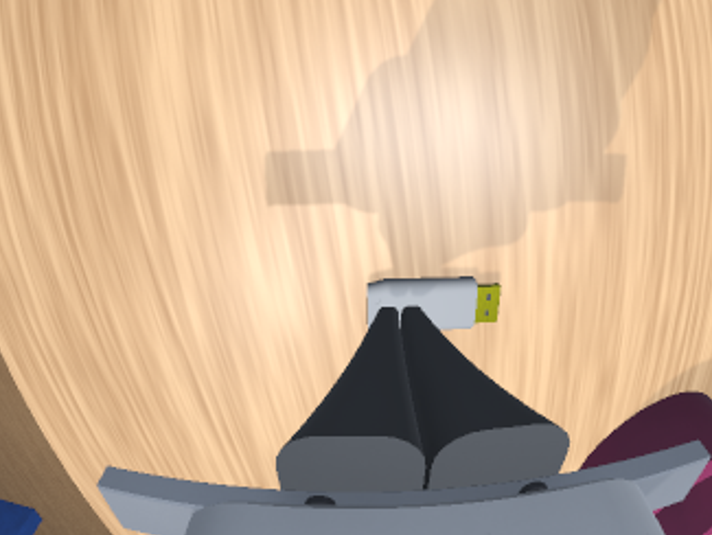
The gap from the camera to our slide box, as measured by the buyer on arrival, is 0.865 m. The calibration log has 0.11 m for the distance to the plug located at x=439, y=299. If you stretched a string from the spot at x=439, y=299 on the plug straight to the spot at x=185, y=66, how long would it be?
0.087 m
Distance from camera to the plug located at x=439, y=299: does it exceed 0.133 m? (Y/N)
N
